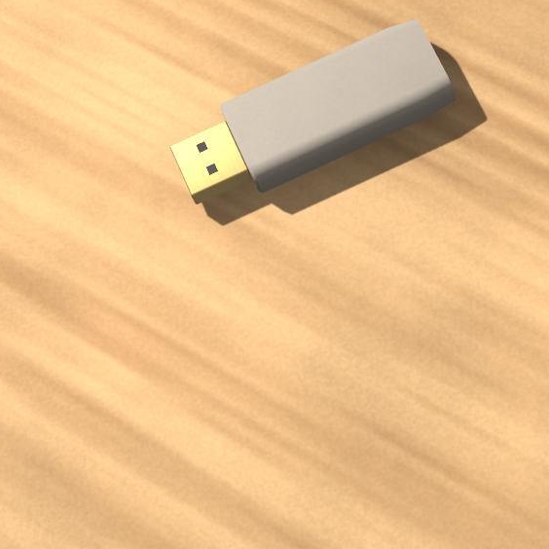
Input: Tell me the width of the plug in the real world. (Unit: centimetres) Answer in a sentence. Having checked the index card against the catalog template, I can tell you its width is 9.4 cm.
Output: For the plug, the width is 1.9 cm.
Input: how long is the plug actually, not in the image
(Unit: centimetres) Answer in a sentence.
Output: The longest visible dimension of the plug is 5.4 cm.
